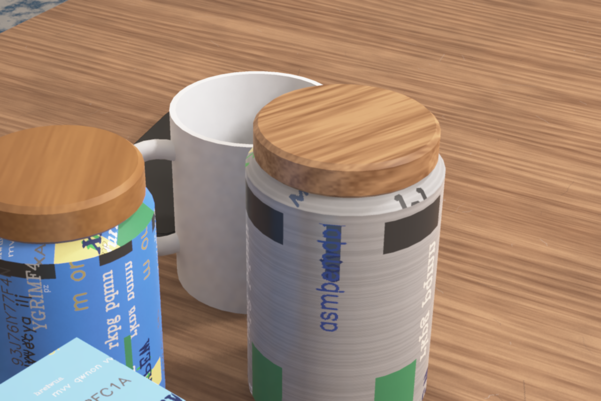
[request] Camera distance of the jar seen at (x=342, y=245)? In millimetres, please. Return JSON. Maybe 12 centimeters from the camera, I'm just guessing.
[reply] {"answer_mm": 448}
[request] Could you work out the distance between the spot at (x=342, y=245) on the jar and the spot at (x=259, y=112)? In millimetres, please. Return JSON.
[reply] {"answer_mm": 69}
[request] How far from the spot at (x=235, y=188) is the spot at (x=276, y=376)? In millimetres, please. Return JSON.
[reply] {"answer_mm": 100}
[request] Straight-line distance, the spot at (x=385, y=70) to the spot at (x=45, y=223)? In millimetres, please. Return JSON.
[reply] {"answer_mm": 503}
